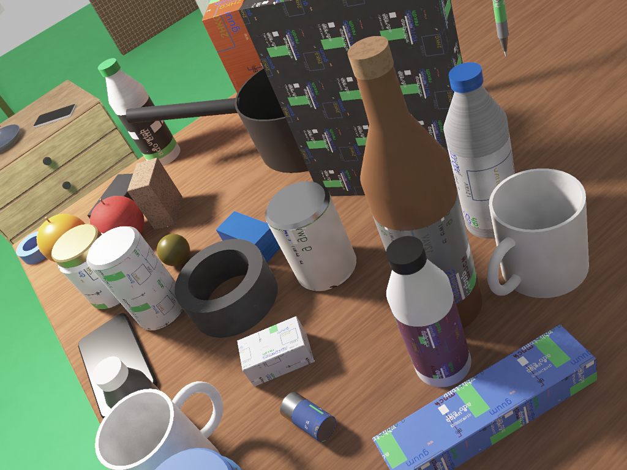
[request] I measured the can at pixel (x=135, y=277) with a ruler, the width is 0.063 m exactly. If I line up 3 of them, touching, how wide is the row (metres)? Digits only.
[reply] 0.189
